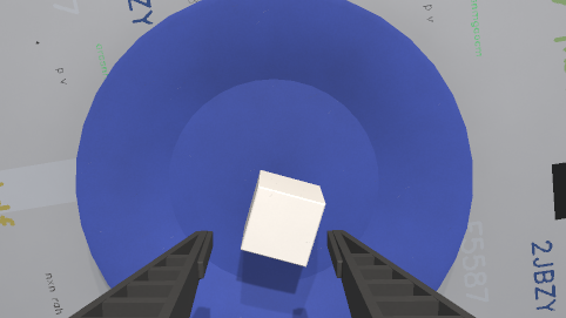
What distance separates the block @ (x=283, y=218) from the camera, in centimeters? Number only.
19.8
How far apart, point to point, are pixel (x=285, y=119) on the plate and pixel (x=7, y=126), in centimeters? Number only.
13.1
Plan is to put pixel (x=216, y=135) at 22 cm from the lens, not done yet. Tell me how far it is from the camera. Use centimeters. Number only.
21.9
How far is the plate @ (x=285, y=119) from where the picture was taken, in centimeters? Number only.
21.8
